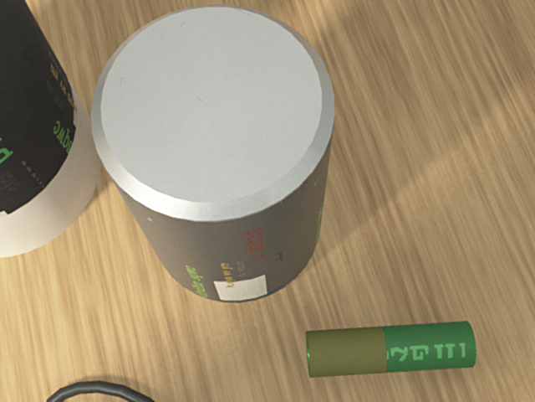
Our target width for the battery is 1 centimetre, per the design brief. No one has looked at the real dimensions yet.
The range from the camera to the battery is 27 centimetres.
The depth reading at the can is 21 centimetres.
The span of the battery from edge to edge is 2 centimetres.
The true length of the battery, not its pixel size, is 6 centimetres.
